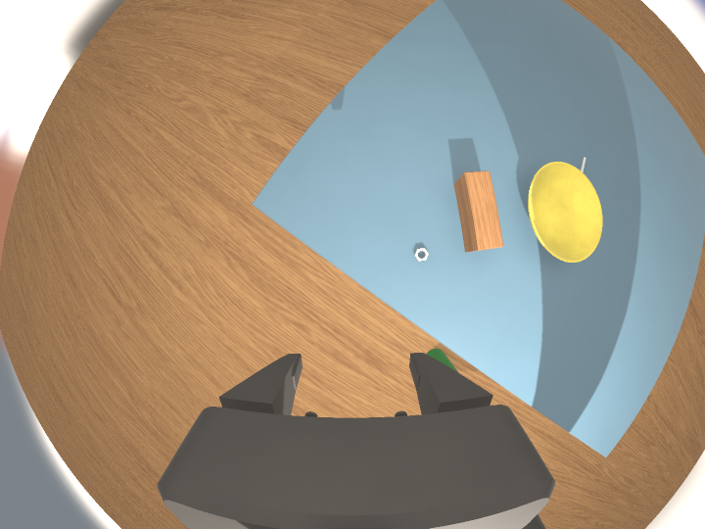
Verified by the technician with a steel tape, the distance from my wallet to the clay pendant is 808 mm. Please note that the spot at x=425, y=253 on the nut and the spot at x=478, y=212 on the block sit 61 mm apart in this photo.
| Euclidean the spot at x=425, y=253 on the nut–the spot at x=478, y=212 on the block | 61 mm |
